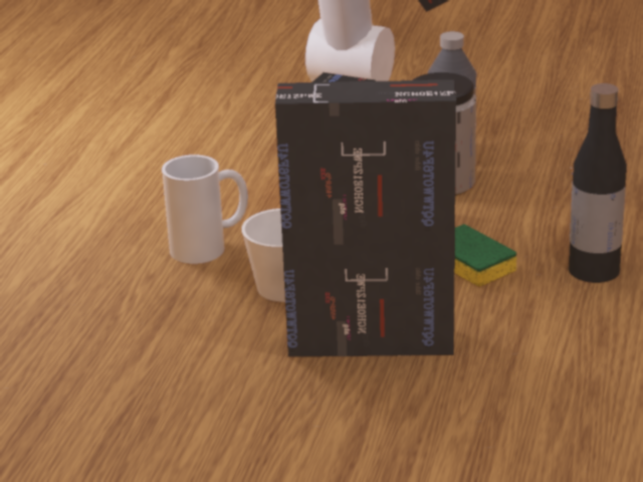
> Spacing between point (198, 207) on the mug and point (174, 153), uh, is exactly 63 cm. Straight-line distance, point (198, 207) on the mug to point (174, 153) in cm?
The segment joining point (198, 207) on the mug and point (174, 153) has a length of 63 cm.
